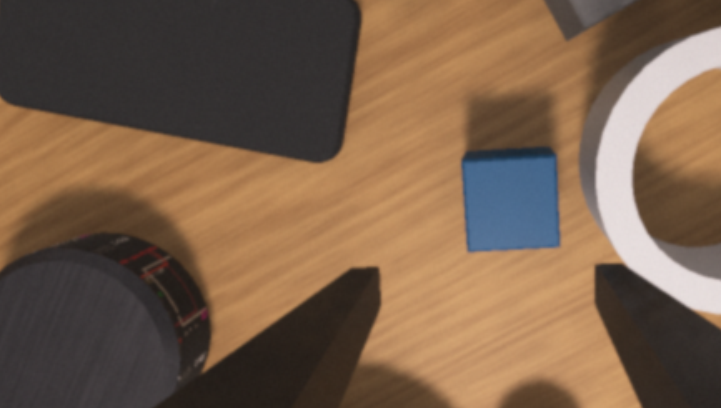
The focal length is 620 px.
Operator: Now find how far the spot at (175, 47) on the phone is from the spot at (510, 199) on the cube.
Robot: 5.9 inches
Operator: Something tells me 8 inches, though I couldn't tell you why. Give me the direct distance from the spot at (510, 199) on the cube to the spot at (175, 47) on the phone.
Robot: 5.9 inches
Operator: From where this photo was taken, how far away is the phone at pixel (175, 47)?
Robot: 10.5 inches
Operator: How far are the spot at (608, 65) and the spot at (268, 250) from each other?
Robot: 6.5 inches
